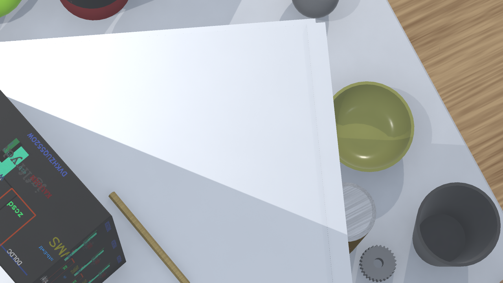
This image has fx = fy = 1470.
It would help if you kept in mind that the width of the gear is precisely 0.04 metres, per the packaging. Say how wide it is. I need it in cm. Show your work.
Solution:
Actual size = 4.0 cm (your figure)
So the width is 4.0 cm.
